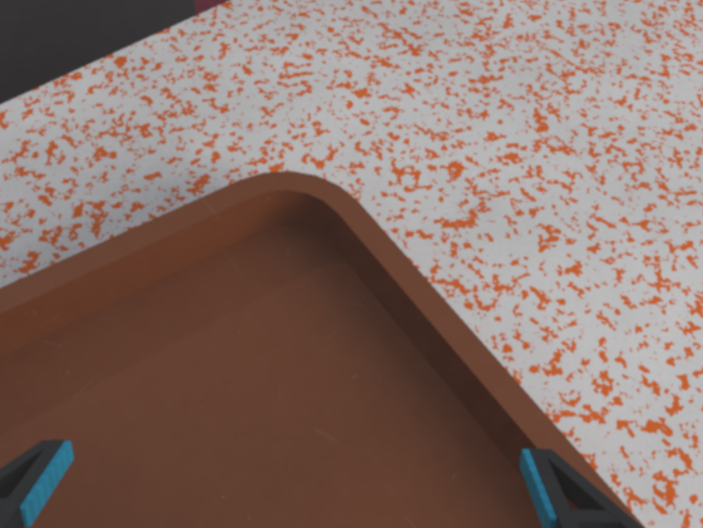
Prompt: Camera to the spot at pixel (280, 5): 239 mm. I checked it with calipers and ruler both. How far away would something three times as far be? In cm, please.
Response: 71.7 cm

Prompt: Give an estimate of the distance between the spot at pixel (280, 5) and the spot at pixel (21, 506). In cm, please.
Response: ~19.4 cm

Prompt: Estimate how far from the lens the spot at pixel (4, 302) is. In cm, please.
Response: ~14.1 cm

